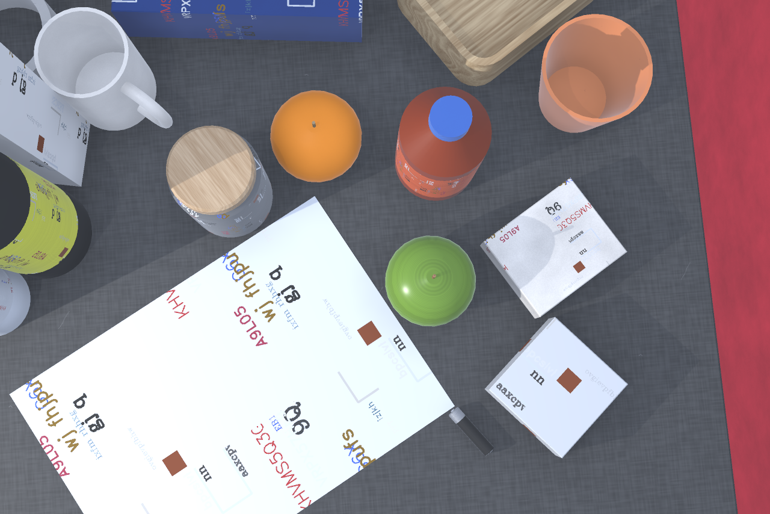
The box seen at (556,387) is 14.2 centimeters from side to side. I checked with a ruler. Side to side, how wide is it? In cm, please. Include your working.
Physical size = 14.2 cm (from the question)
No estimate is needed, so the answer is 14.2 cm.
